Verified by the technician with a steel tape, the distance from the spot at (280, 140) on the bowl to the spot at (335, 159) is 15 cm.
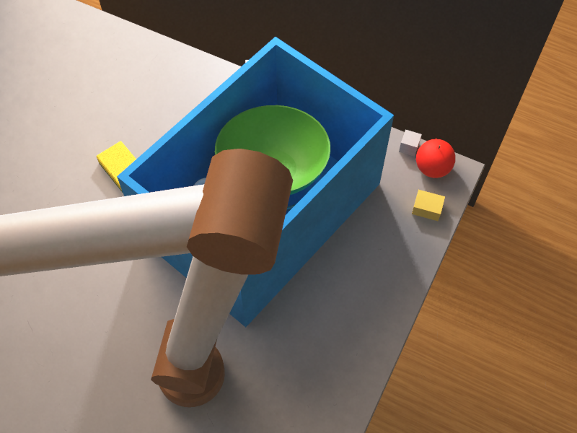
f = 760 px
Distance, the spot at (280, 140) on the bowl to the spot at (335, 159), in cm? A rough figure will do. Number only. 15
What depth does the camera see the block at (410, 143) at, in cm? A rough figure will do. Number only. 145
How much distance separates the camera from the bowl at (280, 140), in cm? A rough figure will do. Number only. 136
